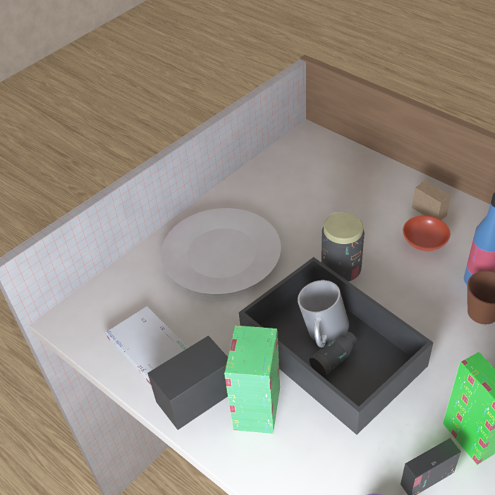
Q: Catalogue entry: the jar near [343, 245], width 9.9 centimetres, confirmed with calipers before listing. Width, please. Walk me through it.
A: True size ≈ 9.9 cm (given)
There's nothing to calculate: the width is 9.9 cm.
